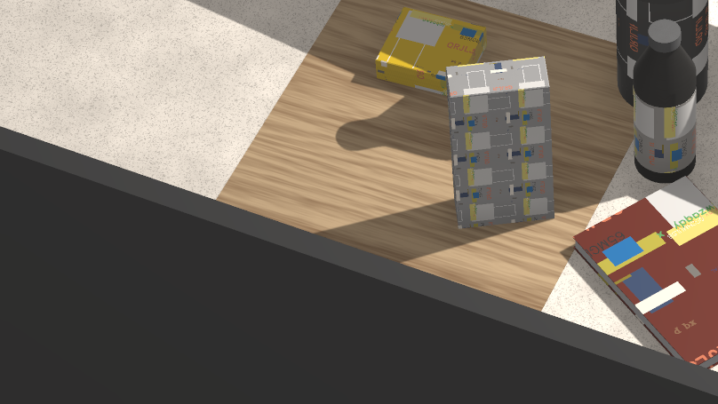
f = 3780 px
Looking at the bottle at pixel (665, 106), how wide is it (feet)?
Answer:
0.2
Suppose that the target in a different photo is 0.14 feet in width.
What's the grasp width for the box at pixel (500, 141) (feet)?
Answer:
0.3
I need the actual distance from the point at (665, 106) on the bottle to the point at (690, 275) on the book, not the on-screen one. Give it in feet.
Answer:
0.5
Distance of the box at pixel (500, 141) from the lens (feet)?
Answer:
11.4
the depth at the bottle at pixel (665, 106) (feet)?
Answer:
11.5
